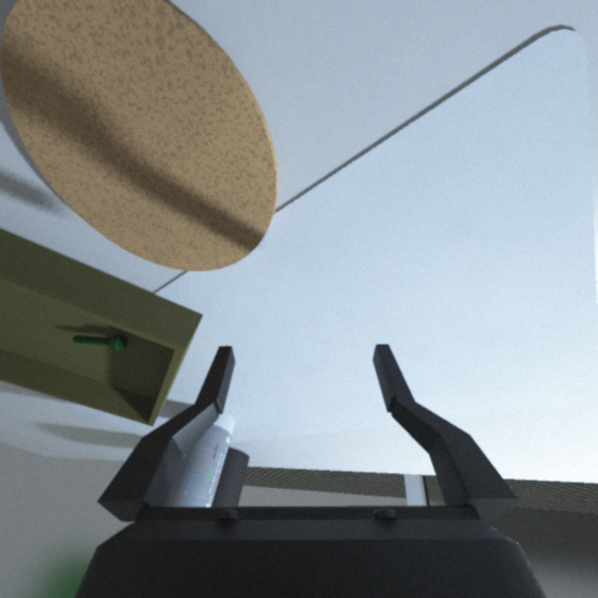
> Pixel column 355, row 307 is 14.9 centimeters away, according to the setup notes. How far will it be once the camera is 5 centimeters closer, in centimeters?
9.9
